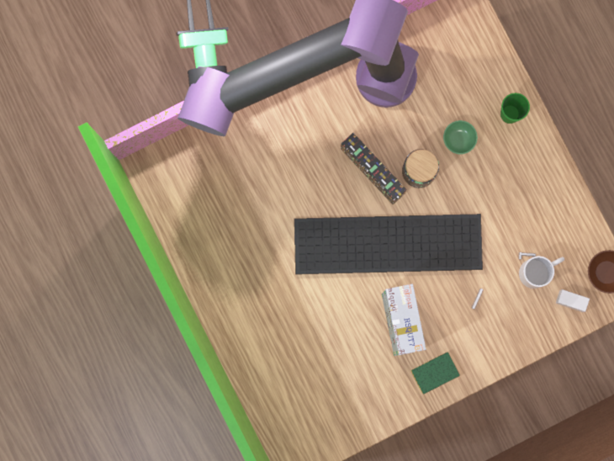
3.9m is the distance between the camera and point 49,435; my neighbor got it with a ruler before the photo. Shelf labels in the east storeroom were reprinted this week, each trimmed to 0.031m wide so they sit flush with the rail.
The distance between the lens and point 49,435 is 3.9m.
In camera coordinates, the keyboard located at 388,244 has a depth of 3.3m.
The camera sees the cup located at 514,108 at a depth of 3.33m.
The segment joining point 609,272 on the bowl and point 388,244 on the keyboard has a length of 0.47m.
